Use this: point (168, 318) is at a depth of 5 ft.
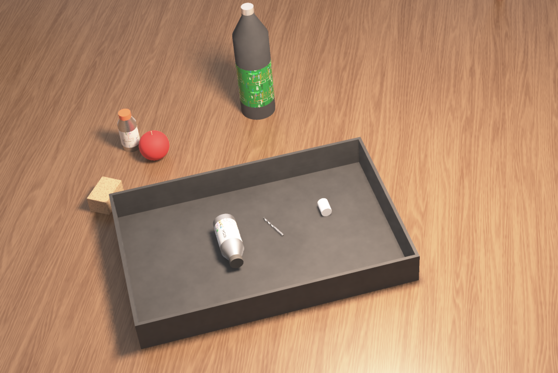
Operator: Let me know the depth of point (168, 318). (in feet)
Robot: 5 ft
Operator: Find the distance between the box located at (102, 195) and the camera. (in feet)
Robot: 5.8 ft
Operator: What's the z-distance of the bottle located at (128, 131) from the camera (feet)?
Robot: 6.1 ft
